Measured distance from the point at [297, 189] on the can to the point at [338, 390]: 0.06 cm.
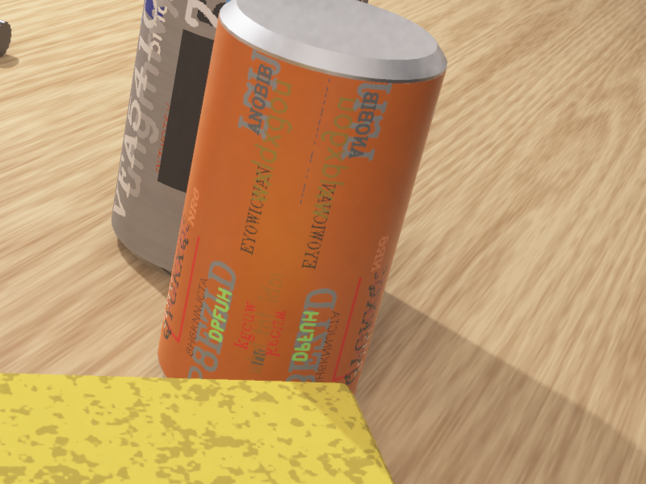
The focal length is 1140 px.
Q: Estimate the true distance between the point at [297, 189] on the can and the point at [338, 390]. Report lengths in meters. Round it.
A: About 0.06m, going by the photo. Is 0.06 cm a typo?
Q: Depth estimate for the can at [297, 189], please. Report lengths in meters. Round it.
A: Roughly 0.31m.
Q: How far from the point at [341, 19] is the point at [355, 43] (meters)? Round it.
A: Roughly 0.02m.
